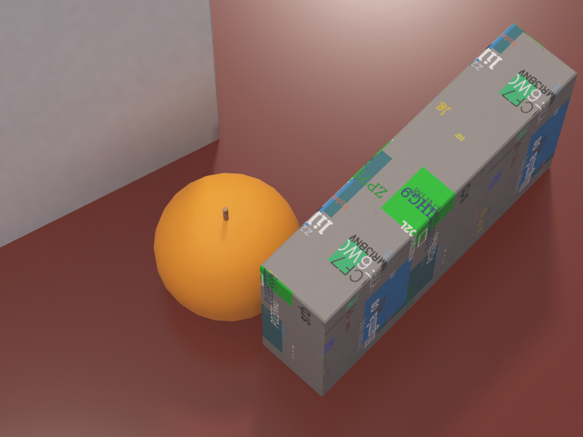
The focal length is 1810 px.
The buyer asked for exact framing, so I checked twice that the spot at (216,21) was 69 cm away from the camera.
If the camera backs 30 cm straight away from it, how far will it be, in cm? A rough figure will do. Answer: 99 cm
